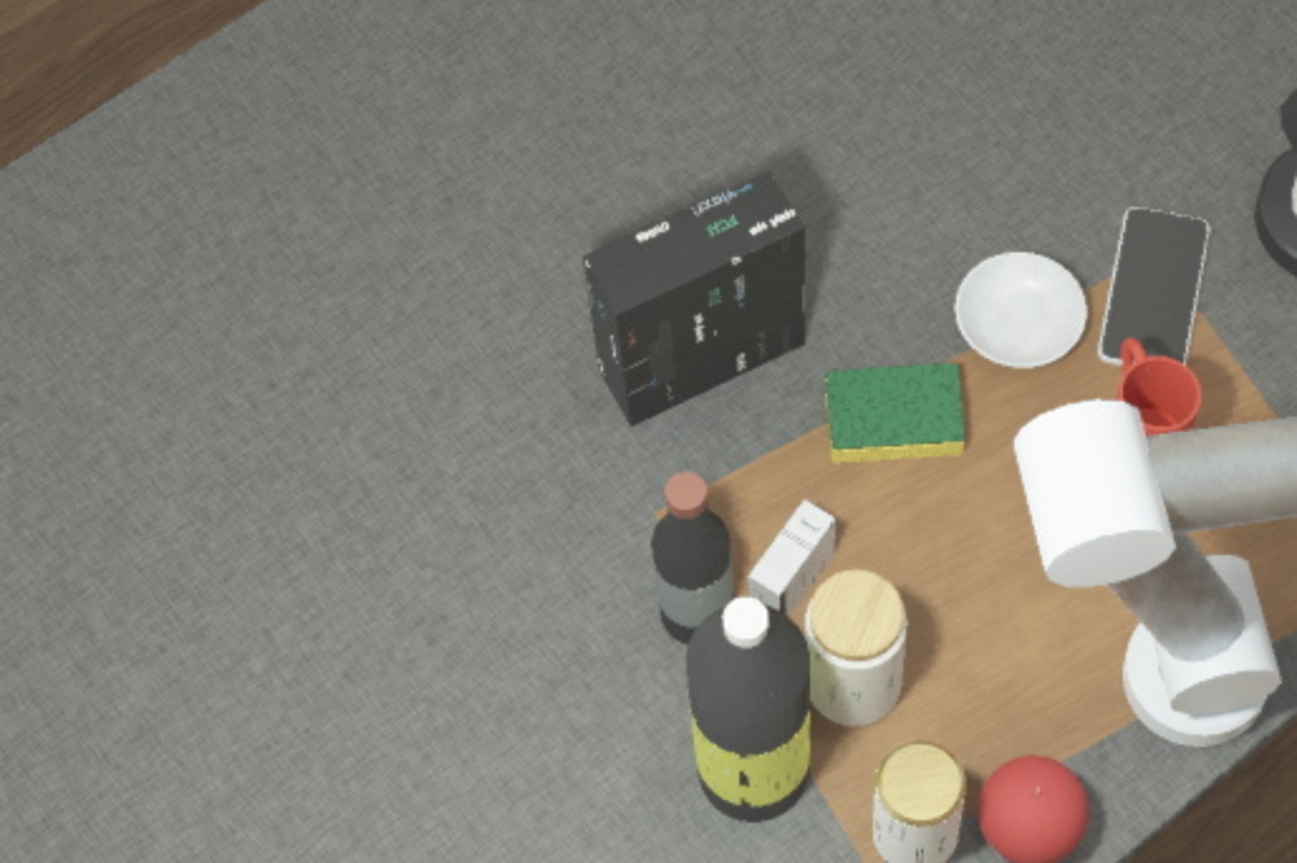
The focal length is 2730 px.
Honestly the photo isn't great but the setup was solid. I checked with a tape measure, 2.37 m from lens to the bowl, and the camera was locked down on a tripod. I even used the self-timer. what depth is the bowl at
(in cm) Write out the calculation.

Depth: about 237.0 cm (from the question)
Answer: 237.0 cm
